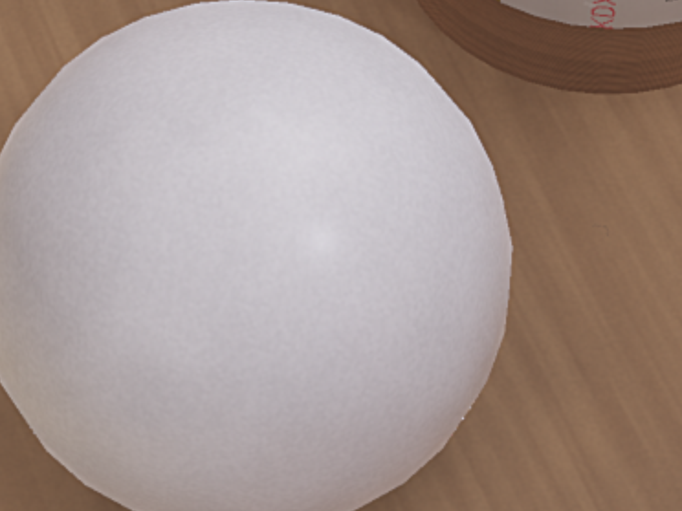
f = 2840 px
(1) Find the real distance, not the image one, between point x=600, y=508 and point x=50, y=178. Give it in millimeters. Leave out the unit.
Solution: 91
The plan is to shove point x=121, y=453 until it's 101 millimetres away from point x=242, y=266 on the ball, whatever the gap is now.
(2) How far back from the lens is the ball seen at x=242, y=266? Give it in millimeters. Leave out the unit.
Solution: 321
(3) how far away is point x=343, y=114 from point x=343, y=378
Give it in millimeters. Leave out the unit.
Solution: 31
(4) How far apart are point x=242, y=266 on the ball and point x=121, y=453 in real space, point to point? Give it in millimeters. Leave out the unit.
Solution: 29
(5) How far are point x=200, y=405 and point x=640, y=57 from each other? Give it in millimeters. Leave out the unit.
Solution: 111
